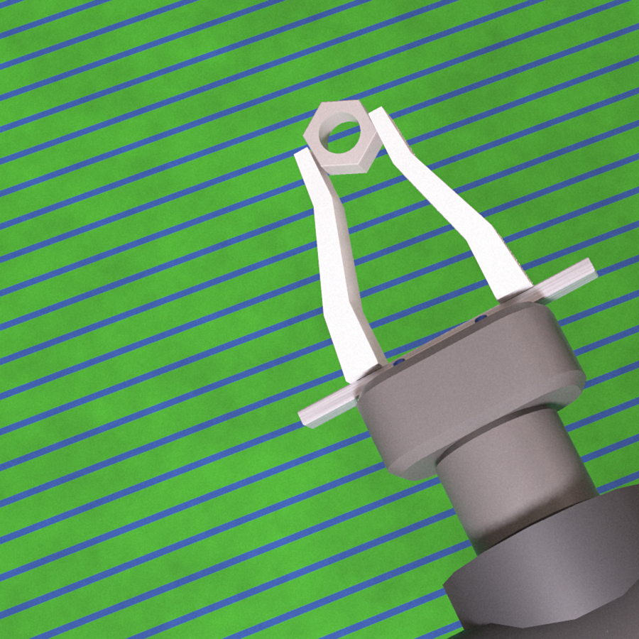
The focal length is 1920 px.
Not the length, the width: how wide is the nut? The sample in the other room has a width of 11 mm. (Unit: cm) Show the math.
Distance ≈ 73.4 cm
Opposite edges: (314, 154), (371, 121)
Size in pixels = √((371 − 314)² + (154 − 121)²) = 66 px
Actual size = distance × size in pixels / focal length = 73.4 × 66 / 1920 = 2.5 cm
